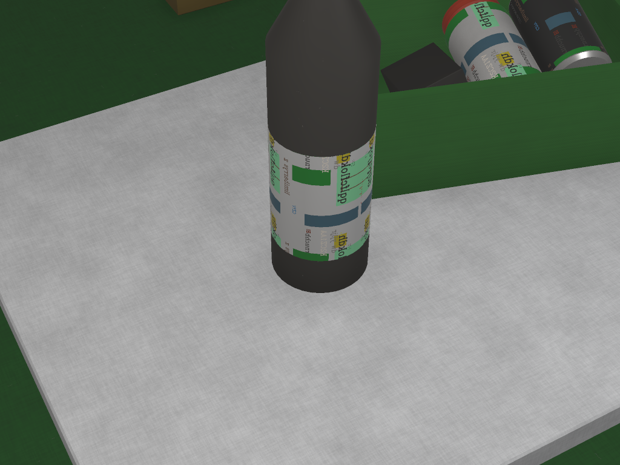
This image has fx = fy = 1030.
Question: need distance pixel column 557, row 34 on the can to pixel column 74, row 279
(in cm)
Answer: 51.4cm.

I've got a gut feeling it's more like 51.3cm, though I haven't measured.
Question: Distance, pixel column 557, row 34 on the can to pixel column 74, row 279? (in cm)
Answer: 51.4cm.

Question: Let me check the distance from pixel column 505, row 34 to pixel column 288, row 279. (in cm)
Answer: 33.2cm.

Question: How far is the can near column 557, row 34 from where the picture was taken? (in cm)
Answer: 100.1cm.

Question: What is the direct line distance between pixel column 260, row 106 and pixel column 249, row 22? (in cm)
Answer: 132.7cm.

